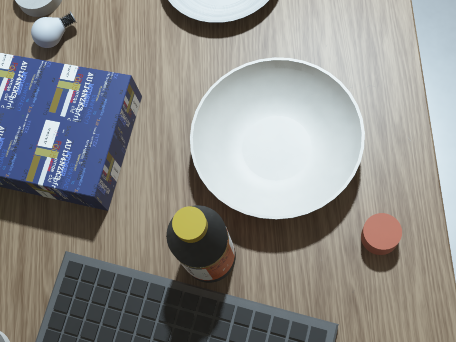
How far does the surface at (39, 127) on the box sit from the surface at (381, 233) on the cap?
Straight line: 0.382 m.
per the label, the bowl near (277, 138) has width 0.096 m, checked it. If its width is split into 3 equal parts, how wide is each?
That would be 0.032 m.
